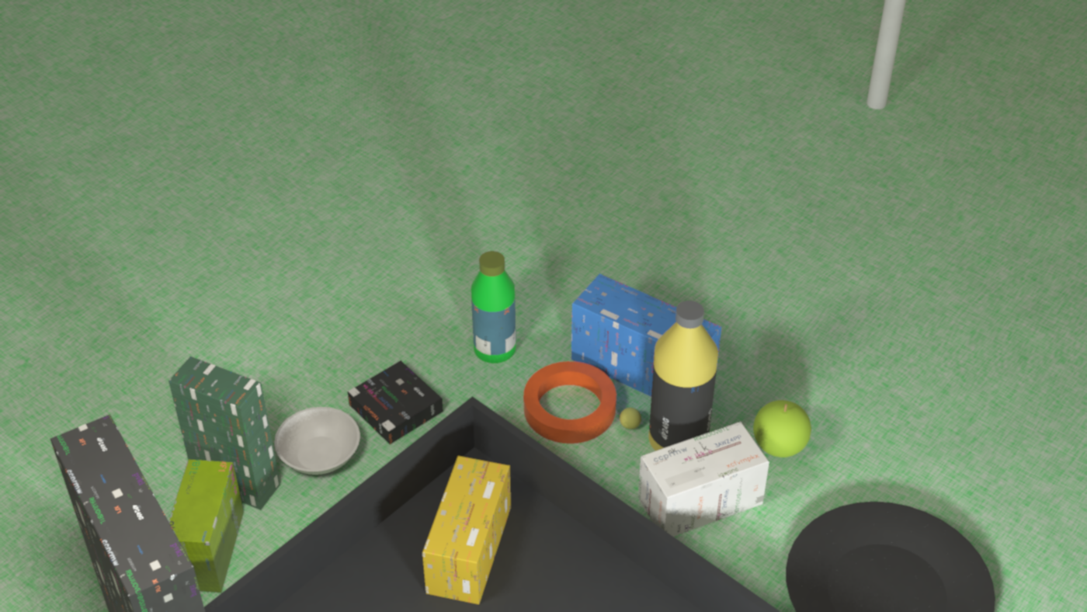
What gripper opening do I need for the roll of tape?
11 cm
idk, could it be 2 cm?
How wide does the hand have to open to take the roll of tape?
11 cm
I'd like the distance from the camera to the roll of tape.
About 180 cm.
